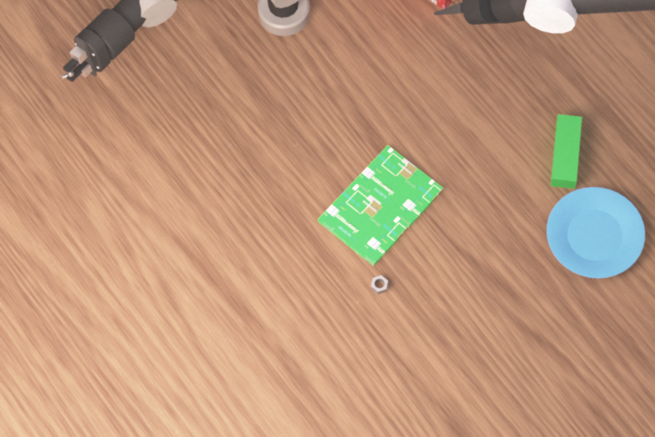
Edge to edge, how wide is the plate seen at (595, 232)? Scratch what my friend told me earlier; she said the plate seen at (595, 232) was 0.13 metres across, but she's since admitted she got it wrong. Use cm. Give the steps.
Distance ≈ 283.2 cm
Edges: (547, 232), (644, 232)
Apparent size = 644 − 547 = 97 px
Focal length ≈ 1700 px
Actual size = distance × apparent size ÷ focal length = 283.2 × 97 ÷ 1700 = 16.2 cm
